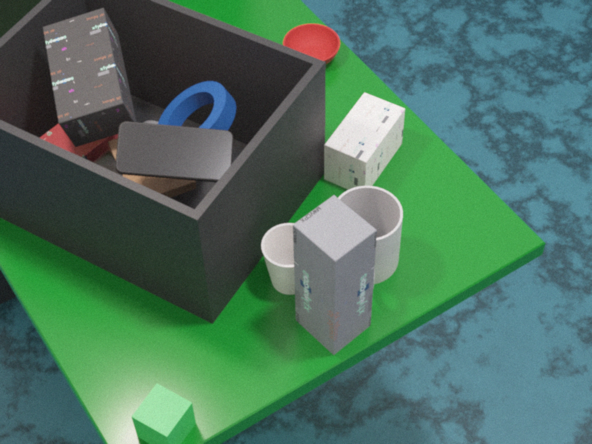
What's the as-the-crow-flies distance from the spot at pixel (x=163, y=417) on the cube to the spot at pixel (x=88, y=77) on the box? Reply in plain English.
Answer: Estimated: 0.45 m.
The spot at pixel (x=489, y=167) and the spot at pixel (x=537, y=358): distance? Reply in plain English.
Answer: Approximately 0.5 m.
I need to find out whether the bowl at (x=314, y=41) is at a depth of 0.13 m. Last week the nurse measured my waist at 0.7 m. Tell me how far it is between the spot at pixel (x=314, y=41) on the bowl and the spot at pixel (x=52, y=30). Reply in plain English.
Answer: I get 0.46 m.
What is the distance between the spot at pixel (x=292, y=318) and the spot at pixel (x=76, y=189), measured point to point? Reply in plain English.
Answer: Just about 0.32 m.
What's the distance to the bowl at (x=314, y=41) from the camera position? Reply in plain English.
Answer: Maybe 1.72 m.
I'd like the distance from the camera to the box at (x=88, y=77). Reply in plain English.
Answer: Roughly 1.39 m.
